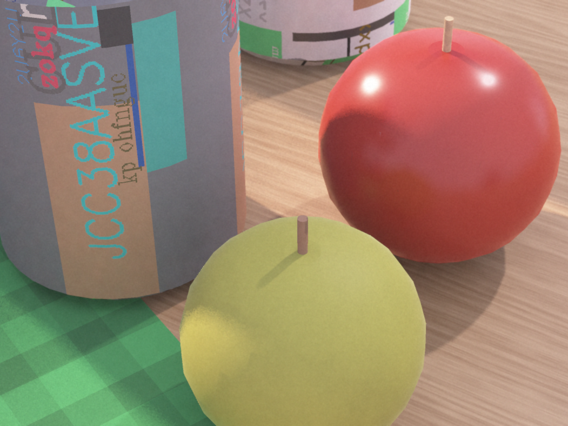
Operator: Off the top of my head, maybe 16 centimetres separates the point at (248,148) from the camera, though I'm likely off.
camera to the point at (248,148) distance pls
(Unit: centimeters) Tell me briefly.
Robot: 41.4 centimetres.
